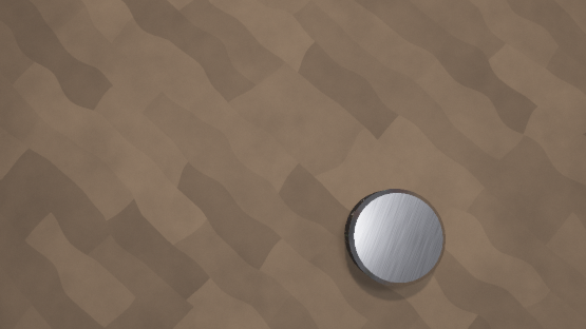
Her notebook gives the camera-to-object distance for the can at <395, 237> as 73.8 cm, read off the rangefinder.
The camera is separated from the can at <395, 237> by 73.8 cm.
